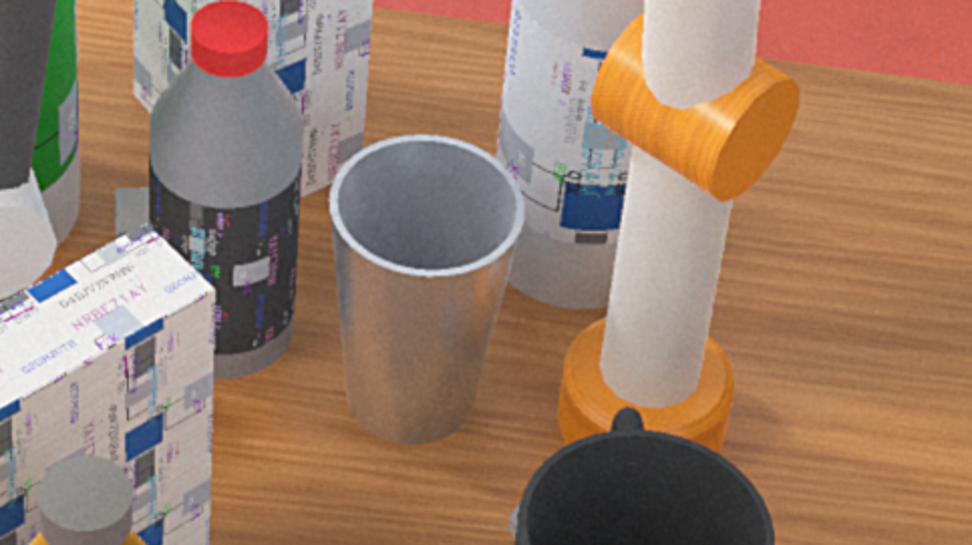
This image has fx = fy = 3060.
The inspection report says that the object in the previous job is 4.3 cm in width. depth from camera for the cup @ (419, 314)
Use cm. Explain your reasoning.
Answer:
Real span ≈ 6.5 cm
Opposite edges: (337, 289), (504, 289)
Span in pixels = 504 − 337 = 167 px
Depth = focal length × real span / span in pixels = 3060 × 6.5 / 167 = 119.1 cm
